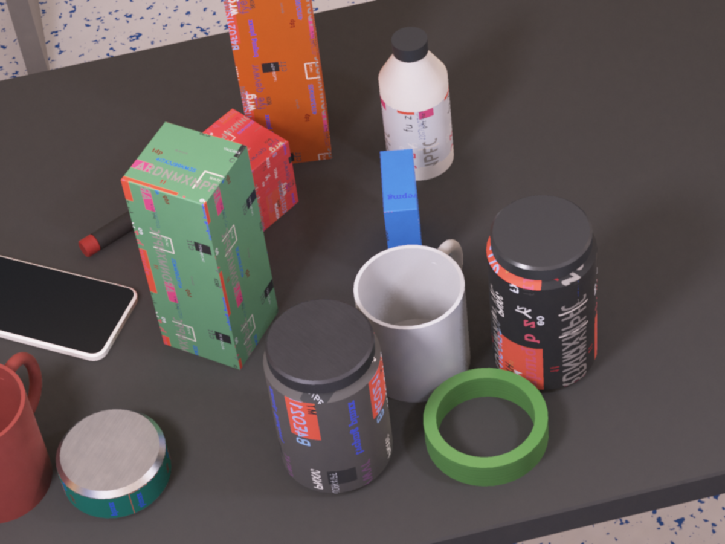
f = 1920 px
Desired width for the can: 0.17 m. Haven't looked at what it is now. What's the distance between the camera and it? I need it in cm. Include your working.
Actual size ≈ 8.3 cm
Endpoints: (61, 481), (166, 446)
Size in pixels = sqrt((166 - 61)^2 + (481 - 446)^2) = 111 px
Distance = focal length * actual size / size in pixels = 1920 * 8.3 / 111 = 143.6 cm
